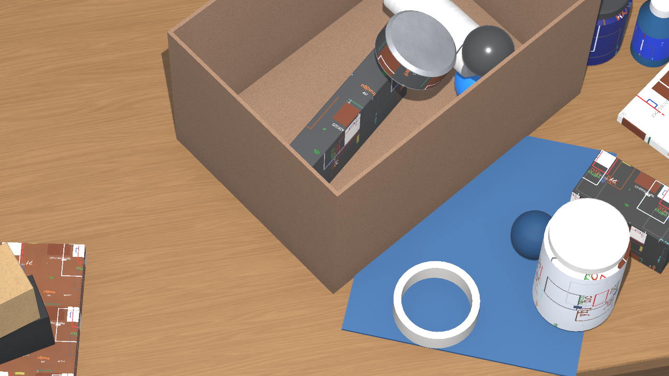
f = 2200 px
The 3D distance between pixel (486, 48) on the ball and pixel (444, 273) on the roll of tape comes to 25 centimeters.
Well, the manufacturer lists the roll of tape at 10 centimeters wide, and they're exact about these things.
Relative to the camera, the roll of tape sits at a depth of 261 centimeters.
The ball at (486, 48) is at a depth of 257 centimeters.
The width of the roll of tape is 10 centimeters.
